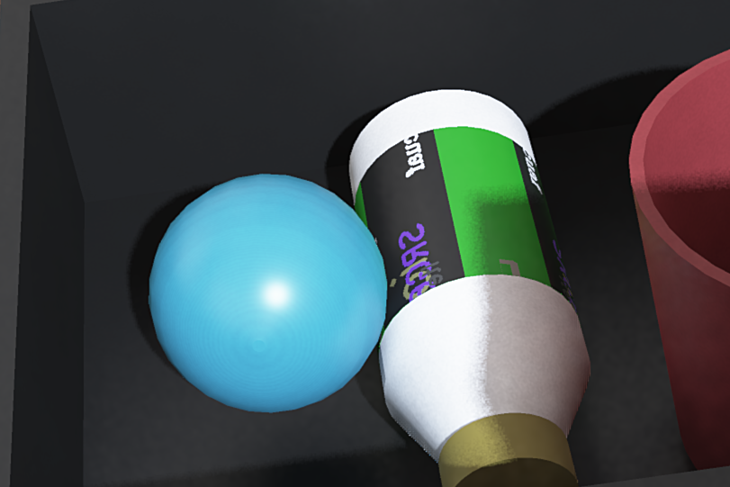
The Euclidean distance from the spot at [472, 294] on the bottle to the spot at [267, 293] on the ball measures 49 millimeters.
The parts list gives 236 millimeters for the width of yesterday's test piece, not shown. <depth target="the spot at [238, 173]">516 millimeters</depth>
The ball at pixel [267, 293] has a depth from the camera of 391 millimeters.
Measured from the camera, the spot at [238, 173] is 516 millimeters away.
